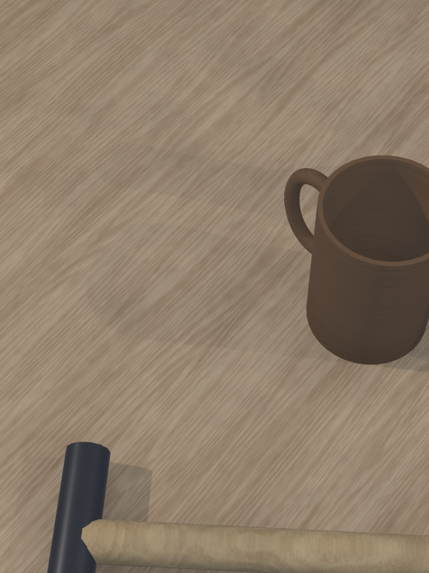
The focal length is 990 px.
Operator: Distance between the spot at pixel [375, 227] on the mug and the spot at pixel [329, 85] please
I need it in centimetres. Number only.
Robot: 17.8
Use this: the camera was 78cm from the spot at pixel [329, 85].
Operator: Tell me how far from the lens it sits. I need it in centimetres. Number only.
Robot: 78
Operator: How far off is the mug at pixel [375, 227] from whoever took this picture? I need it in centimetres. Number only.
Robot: 64.7
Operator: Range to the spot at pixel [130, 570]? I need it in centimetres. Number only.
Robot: 57.1
